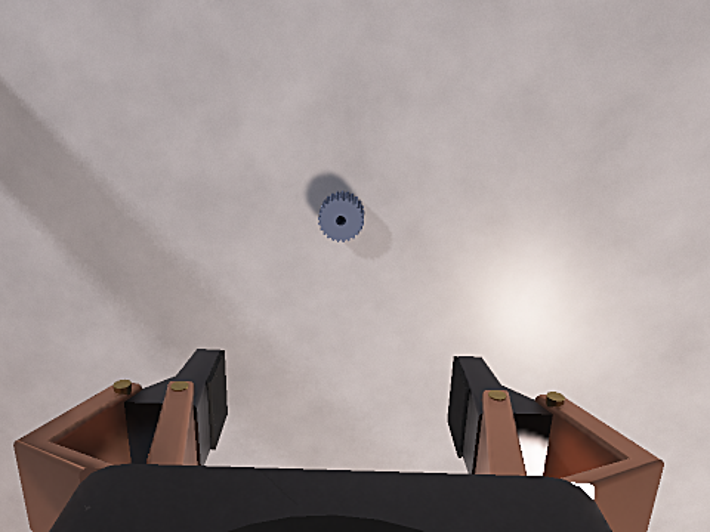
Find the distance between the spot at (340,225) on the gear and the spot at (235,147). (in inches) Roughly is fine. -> roughly 3 inches
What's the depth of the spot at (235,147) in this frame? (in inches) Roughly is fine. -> roughly 15 inches
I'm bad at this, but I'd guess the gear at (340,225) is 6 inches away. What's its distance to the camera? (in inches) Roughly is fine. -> roughly 15 inches
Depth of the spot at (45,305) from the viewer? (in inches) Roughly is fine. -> roughly 16 inches
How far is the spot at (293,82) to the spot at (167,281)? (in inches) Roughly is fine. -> roughly 7 inches
